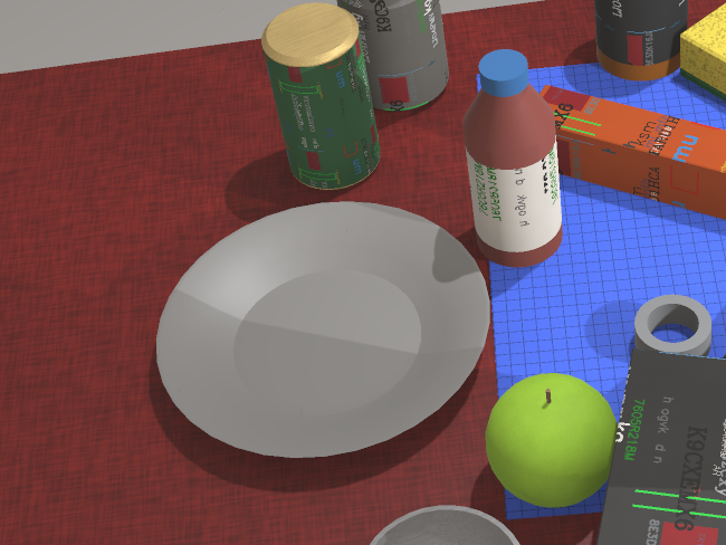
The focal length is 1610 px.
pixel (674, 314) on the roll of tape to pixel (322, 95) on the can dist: 27 cm
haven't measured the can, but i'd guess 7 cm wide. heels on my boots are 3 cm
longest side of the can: 13 cm
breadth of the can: 6 cm
